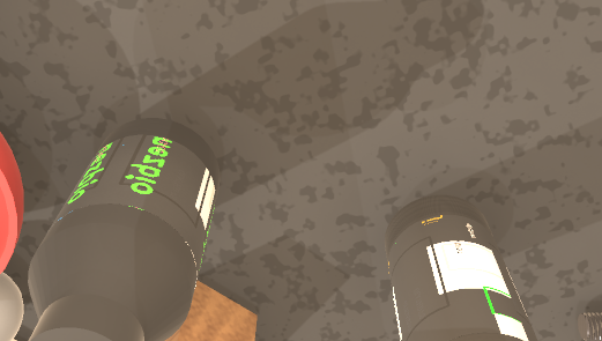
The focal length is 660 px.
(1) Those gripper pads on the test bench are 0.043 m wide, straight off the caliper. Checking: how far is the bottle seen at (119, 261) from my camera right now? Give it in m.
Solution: approximately 0.191 m
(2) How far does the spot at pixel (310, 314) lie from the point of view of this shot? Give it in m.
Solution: approximately 0.308 m
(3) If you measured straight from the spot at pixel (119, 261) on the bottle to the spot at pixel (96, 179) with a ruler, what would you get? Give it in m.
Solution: approximately 0.041 m
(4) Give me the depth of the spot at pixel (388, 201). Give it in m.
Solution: approximately 0.277 m
